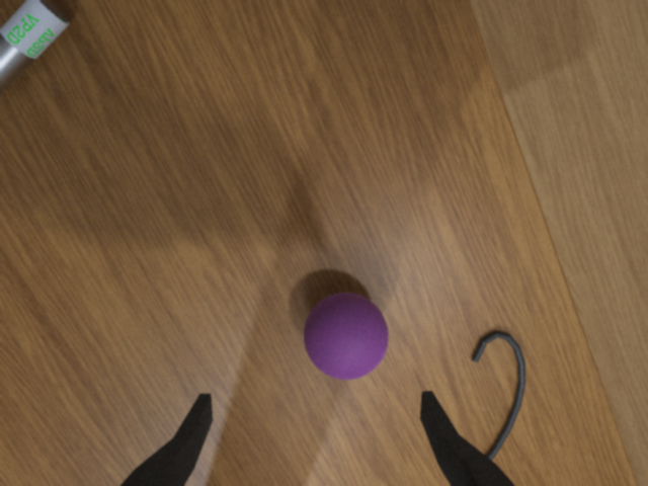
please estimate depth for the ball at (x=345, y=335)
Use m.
About 0.233 metres from the camera.

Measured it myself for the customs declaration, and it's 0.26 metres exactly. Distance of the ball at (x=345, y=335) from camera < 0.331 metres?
Yes

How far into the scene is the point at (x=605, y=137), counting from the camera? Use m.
That's 1.166 metres.

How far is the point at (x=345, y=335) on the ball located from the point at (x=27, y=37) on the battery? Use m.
It comes to 0.287 metres.

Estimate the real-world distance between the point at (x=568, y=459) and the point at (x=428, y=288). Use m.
0.213 metres

